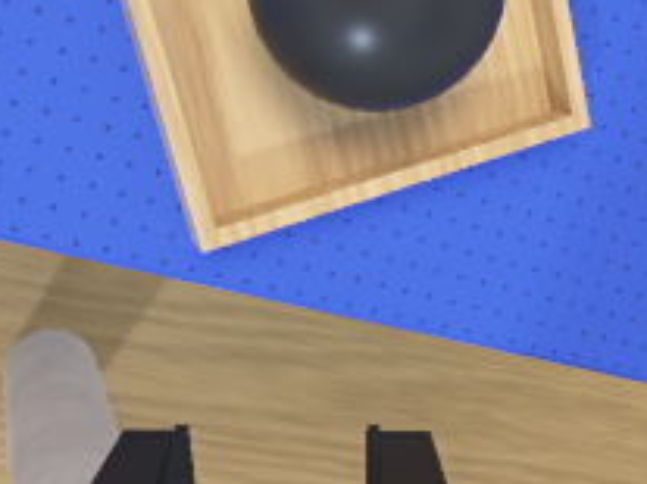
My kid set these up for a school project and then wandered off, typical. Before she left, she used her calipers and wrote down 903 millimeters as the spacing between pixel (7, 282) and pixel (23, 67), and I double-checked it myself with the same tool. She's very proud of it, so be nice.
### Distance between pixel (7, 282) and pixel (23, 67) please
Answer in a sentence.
As the crow flies, pixel (7, 282) to pixel (23, 67) is 903 millimeters.

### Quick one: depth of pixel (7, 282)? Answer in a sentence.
The scene depth at pixel (7, 282) is 1185 millimeters.

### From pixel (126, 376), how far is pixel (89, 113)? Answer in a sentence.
Taking depth into account, pixel (126, 376) and pixel (89, 113) are 946 millimeters apart.

